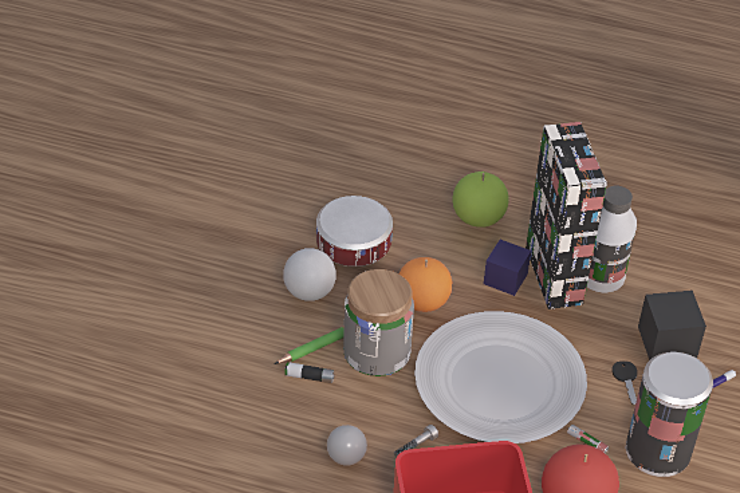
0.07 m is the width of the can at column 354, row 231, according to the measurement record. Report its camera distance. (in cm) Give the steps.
Actual size = 7.0 cm (from the question)
Edges: (317, 231), (392, 231)
Size in pixels = 392 - 317 = 75 px
Focal length ≈ 1550 px
Distance from the camera = focal length × actual size / size in pixels = 1550 × 7.0 / 75 = 144.7 cm
